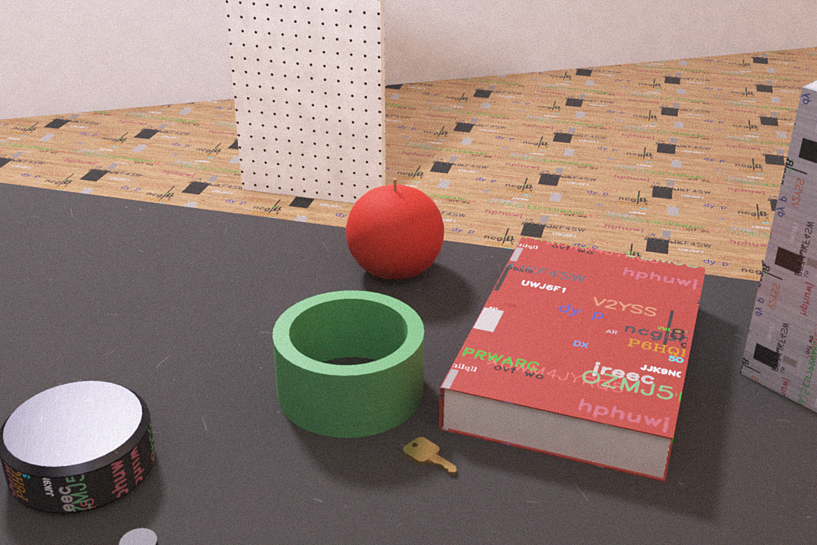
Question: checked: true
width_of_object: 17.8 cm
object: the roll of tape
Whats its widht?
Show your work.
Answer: Real size = 17.8 cm (from the question)
There's nothing to calculate: the width is 17.8 cm.
